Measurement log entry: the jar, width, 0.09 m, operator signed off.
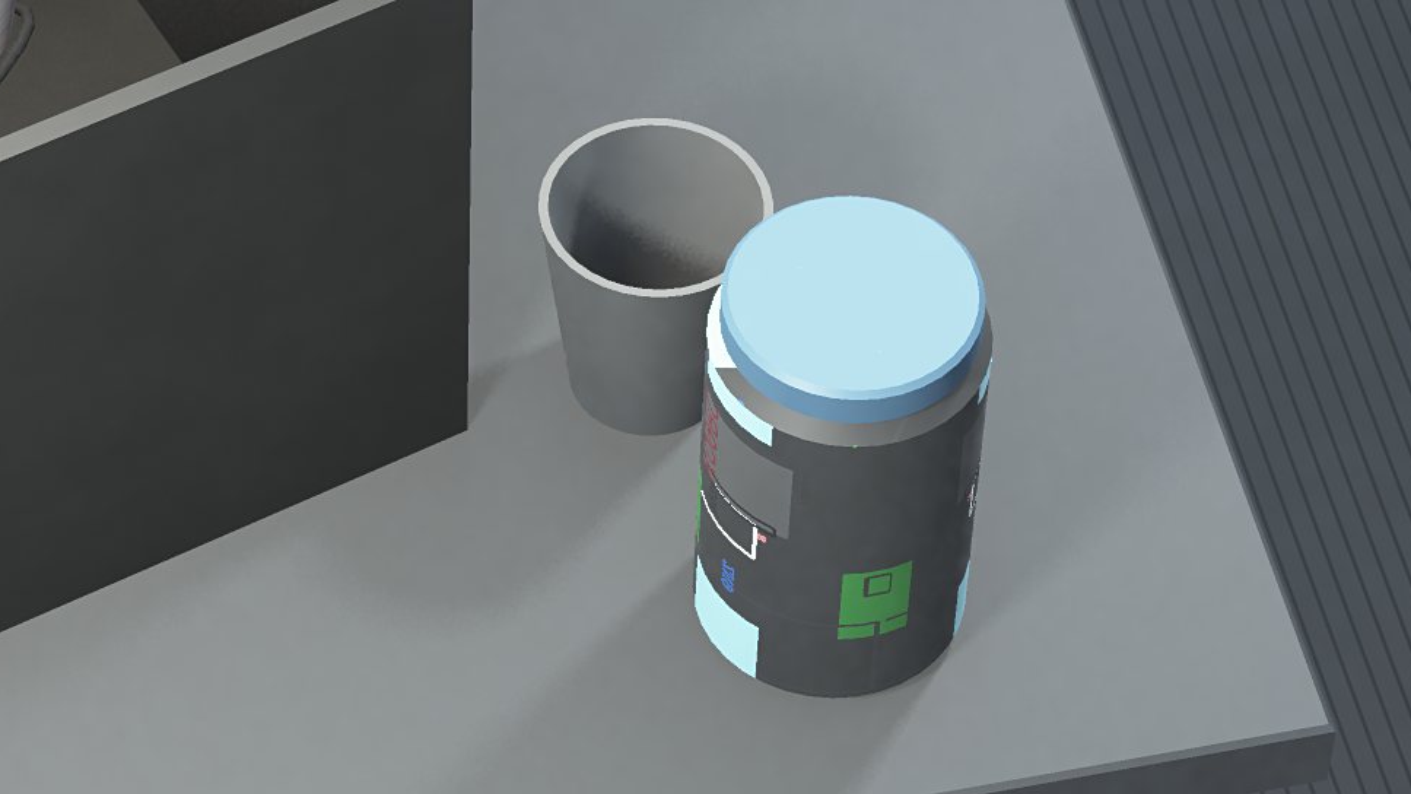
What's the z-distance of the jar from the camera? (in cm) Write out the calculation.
Actual size ≈ 9.0 cm (your figure)
Endpoints: (700, 438), (979, 454)
Size in the image = √((979 − 700)² + (454 − 438)²) = 279 px
Focal length ≈ 6830 px
Distance = focal length × actual size ÷ size in the image = 6830 × 9.0 ÷ 279 = 220.3 cm
